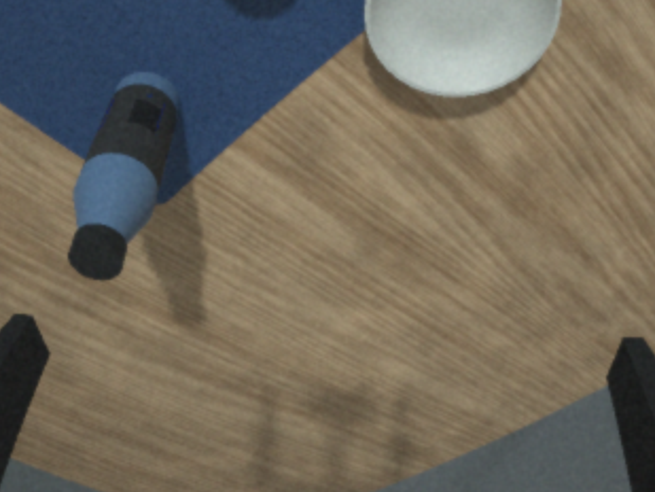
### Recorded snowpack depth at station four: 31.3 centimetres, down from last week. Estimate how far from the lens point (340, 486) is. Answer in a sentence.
It's about 91.1 centimetres away.

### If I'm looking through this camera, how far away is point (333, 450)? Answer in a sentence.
Point (333, 450) sits about 81.2 centimetres away.

